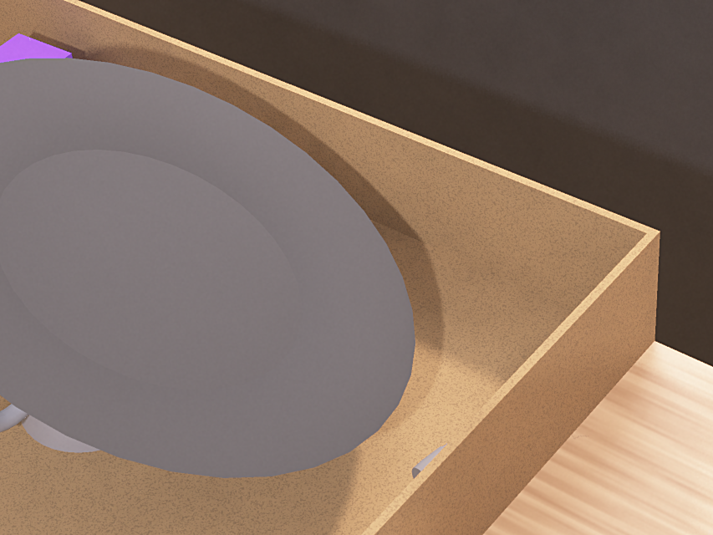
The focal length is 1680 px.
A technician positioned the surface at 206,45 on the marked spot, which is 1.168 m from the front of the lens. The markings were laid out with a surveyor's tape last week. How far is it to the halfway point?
0.584 m
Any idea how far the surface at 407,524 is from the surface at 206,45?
0.679 m
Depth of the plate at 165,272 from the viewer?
0.599 m
